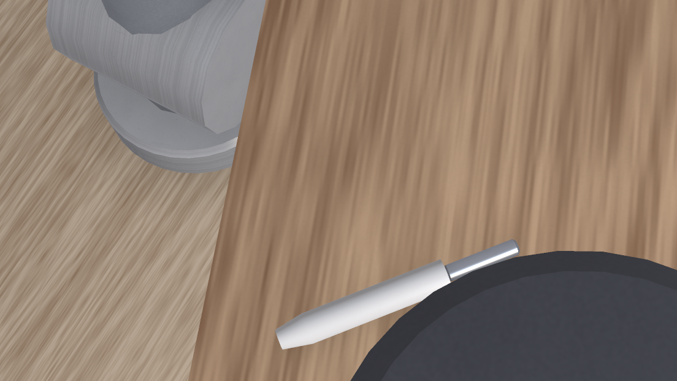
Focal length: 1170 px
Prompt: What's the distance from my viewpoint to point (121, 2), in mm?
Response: 683 millimetres

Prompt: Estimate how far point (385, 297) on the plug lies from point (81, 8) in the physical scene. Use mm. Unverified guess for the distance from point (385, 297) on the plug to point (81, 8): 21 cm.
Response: 500 millimetres

